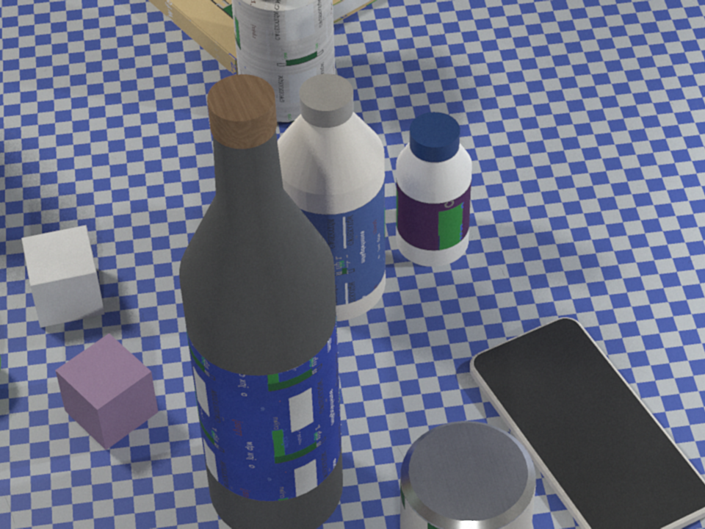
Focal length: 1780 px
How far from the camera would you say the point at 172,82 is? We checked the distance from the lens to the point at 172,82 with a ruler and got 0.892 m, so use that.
0.892 m
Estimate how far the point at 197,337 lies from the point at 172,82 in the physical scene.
0.288 m
